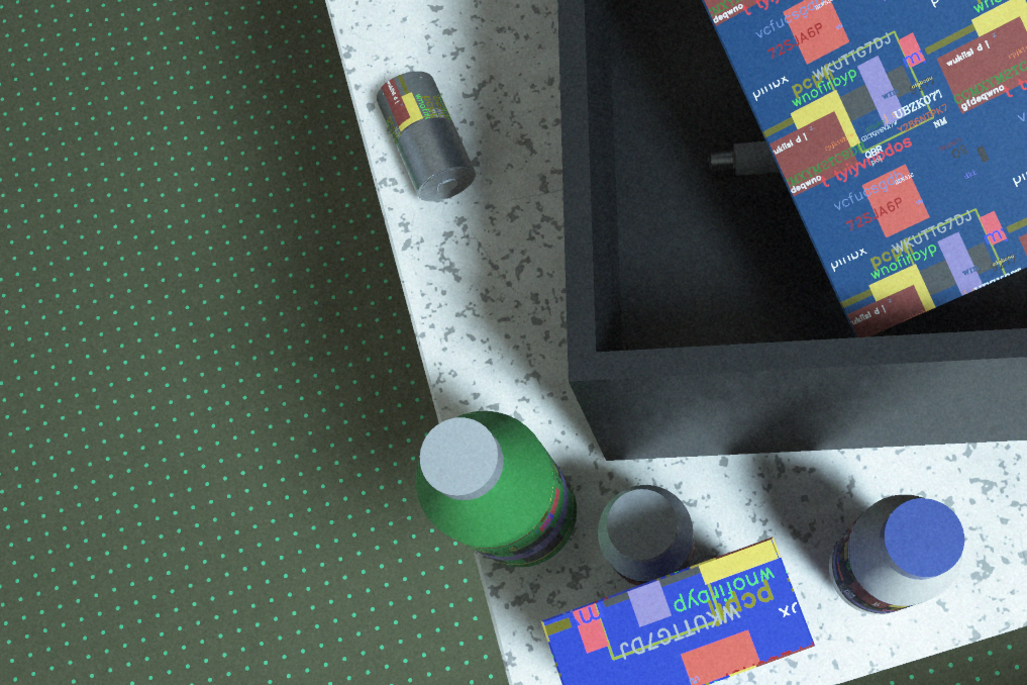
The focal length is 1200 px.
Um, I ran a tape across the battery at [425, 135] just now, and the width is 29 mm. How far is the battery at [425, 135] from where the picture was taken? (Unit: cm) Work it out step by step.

Physical span ≈ 2.9 cm, as given
Edges: (397, 148), (453, 123)
Span in the image = √((453 − 397)² + (148 − 123)²) = 61 px
Distance from the camera = focal length × physical span ÷ span in the image = 1200 × 2.9 ÷ 61 = 57.0 cm
